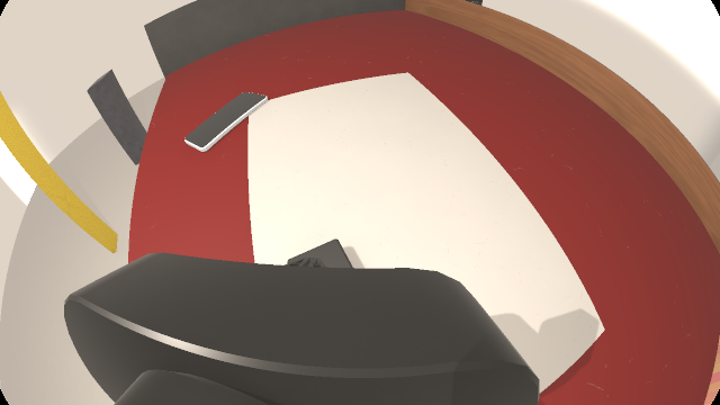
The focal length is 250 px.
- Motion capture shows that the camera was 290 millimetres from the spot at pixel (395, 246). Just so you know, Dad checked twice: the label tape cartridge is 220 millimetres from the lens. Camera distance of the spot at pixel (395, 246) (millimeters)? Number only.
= 290
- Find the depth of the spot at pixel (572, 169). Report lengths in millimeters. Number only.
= 362
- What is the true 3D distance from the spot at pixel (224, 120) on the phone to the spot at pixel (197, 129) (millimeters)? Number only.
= 67
